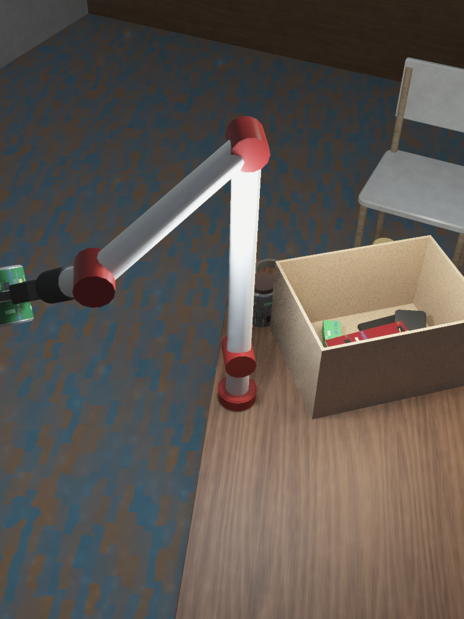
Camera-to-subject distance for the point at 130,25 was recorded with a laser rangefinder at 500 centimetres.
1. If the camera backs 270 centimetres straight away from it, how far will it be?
770 centimetres
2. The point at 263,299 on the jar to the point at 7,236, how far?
187 centimetres
